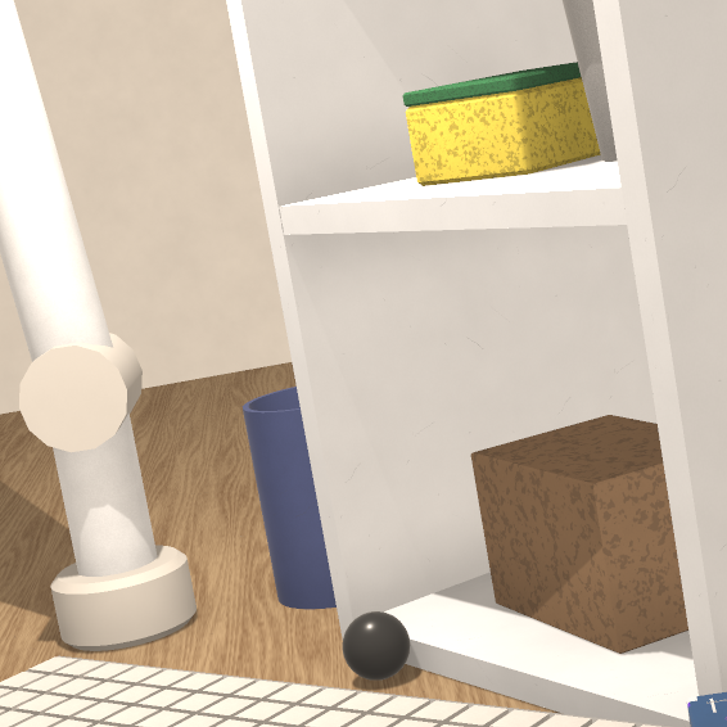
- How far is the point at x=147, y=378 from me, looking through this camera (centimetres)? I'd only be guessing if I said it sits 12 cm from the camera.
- About 333 cm
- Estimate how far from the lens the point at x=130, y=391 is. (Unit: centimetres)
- About 91.1 cm
